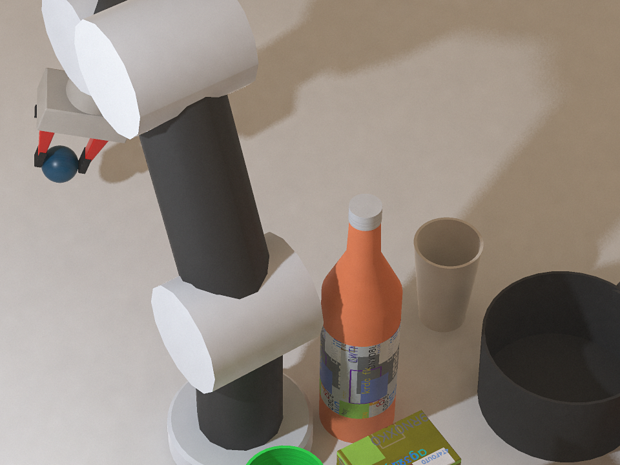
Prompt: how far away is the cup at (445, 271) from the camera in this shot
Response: 1.92 metres.

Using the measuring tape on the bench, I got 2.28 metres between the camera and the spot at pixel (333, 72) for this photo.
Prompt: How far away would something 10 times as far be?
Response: 22.8 metres.

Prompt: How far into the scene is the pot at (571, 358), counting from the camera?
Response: 1.98 metres.

